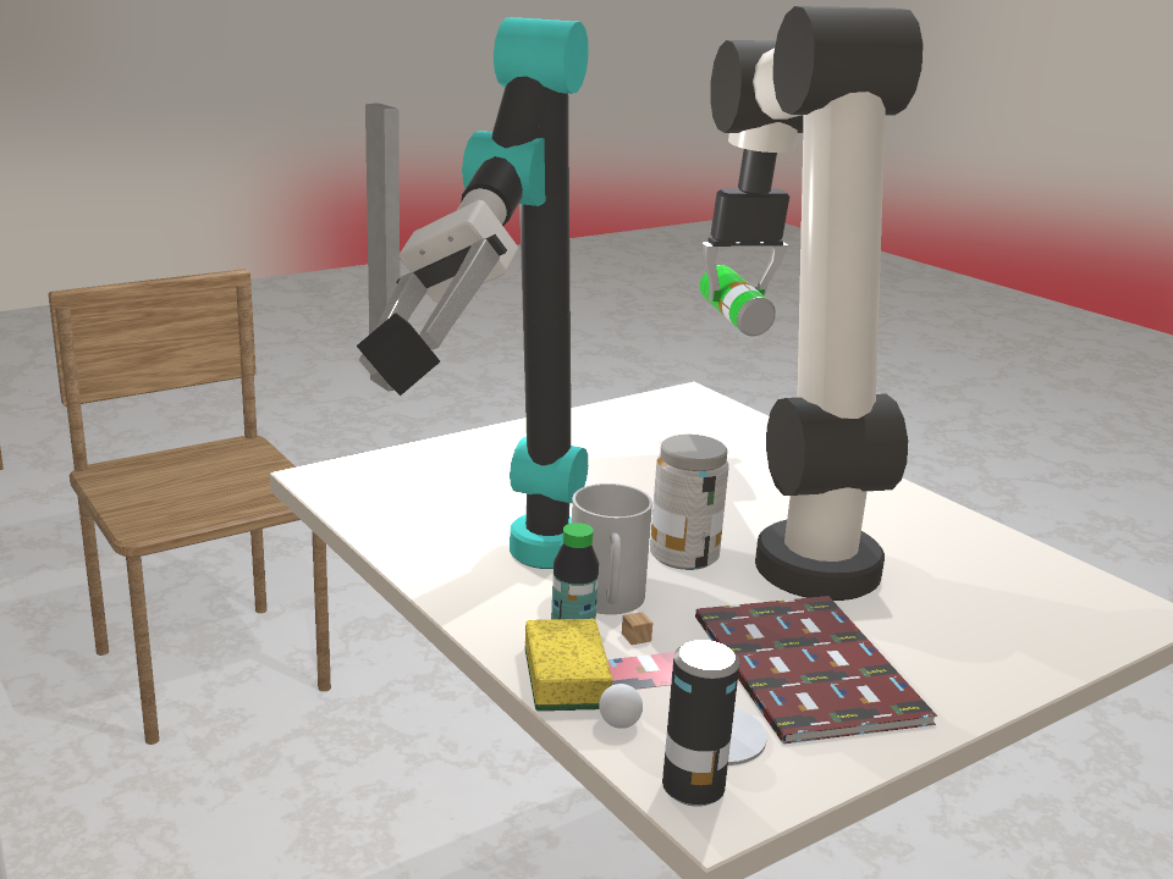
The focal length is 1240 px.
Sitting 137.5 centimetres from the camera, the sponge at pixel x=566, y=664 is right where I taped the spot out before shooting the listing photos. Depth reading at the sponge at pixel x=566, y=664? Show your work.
Distance from the camera = 137.5 cm (given)
Answer: 137.5 cm
